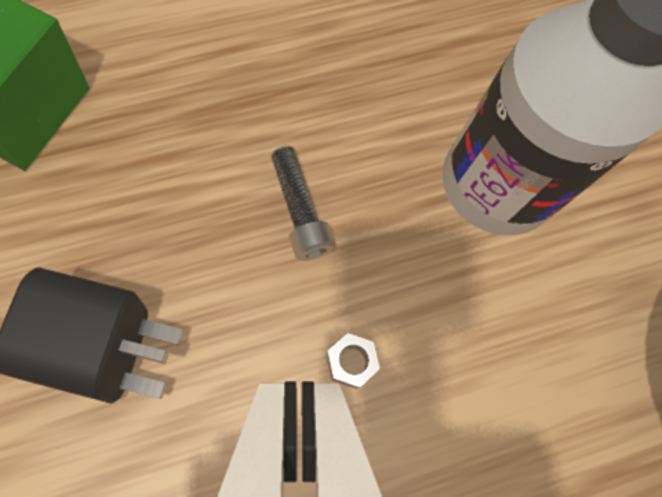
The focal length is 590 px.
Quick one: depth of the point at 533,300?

Depth: 27.2 centimeters.

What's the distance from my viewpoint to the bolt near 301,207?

Its depth is about 25.8 centimeters.

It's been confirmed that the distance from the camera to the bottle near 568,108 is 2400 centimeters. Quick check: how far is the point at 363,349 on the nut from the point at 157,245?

10.2 centimeters

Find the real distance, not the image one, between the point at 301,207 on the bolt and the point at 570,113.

Straight line: 11.2 centimeters.

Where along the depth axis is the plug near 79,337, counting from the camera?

The camera is 20.2 centimeters from the plug near 79,337.

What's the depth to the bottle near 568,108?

2400 centimeters can't be right. It looks like about 19.6 centimeters.

